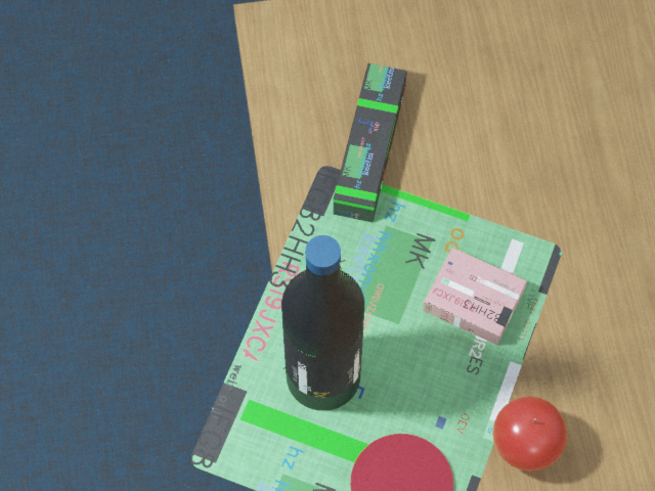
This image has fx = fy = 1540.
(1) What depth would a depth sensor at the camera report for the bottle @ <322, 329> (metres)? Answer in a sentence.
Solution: I'd estimate 1.37 meters.
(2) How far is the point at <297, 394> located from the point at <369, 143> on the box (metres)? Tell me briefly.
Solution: 0.29 meters
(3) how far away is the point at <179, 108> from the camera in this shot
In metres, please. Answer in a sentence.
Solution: The camera is 2.44 meters from the point at <179, 108>.
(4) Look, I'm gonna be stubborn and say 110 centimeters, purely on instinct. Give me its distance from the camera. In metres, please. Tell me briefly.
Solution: 2.44 meters, roughly.
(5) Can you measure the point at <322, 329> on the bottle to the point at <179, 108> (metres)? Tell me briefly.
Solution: Looks like 1.13 meters.
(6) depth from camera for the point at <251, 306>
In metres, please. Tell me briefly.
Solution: Approximately 2.3 meters.
